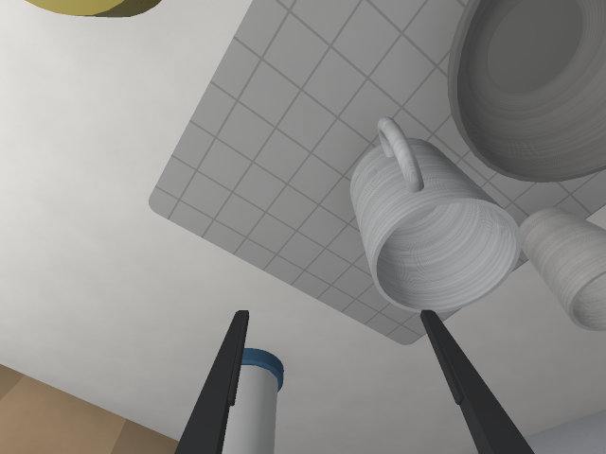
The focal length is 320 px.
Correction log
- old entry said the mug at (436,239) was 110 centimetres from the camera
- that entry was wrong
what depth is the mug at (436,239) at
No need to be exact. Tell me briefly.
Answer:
About 28 centimetres.
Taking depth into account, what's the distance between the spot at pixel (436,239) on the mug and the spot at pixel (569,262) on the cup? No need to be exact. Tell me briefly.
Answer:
Somewhere around 10 centimetres.
